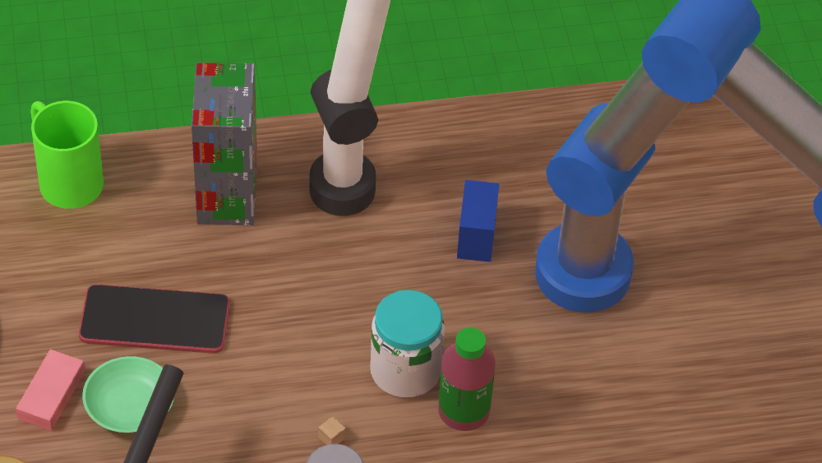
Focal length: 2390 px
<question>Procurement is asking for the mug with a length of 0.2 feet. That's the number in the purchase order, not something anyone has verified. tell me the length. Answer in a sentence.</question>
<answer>My estimate is 0.4 feet.</answer>
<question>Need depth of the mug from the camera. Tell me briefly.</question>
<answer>8.5 feet, roughly.</answer>
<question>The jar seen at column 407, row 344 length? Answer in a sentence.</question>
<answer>It comes to about 0.4 feet.</answer>
